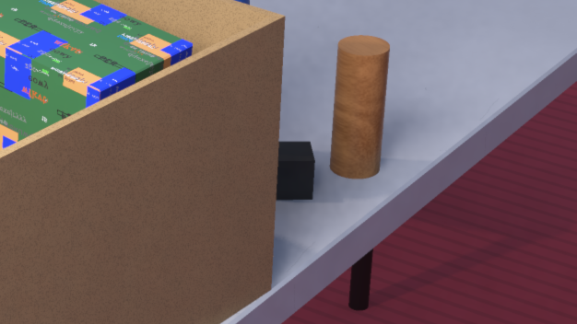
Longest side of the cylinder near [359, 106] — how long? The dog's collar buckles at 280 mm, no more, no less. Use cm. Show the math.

Distance: about 113.0 cm
Opposite edges: (354, 179), (364, 35)
Apparent size = sqrt((364 - 354)^2 + (179 - 35)^2) = 144 px
Focal length: about 1770 px
Physical size = distance * apparent size / focal length = 113.0 * 144 / 1770 = 9.2 cm
